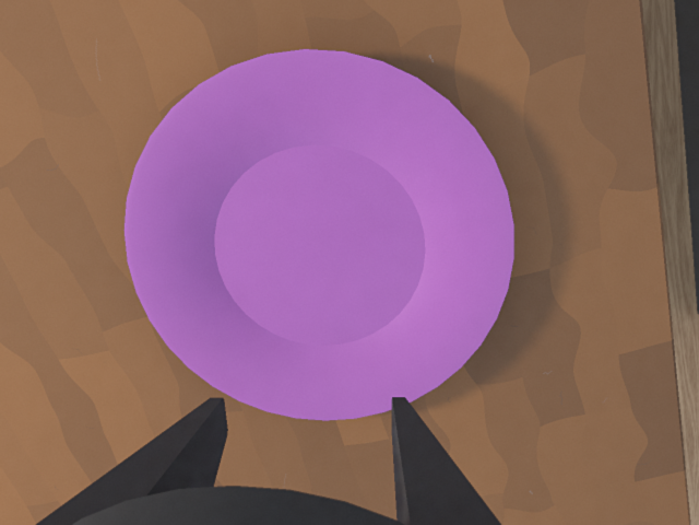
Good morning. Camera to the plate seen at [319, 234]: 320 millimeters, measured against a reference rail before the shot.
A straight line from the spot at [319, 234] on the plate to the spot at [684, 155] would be 1104 millimeters long.
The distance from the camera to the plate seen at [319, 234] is 320 millimeters.
